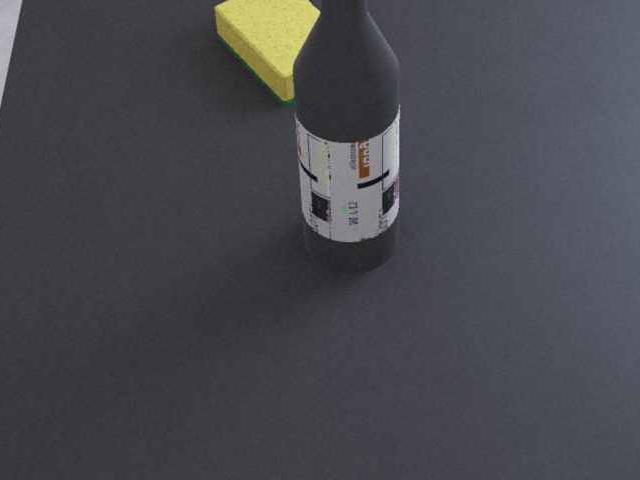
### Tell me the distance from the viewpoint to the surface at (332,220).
107cm

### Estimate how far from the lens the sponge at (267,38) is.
124cm

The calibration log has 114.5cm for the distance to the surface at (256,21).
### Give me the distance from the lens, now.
114.5cm

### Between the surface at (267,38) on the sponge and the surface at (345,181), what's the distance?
23.3cm

